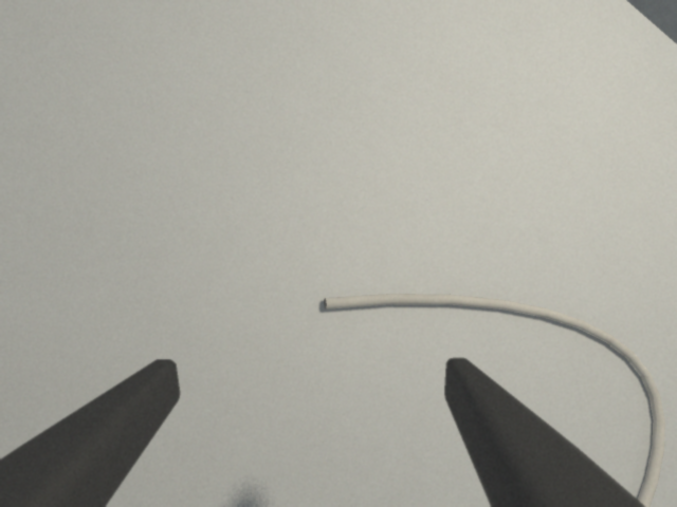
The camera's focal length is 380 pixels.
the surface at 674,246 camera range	27.7 centimeters
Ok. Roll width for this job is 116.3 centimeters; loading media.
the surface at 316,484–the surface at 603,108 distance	33.1 centimeters
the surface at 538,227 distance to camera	24.6 centimeters
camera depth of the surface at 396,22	26 centimeters
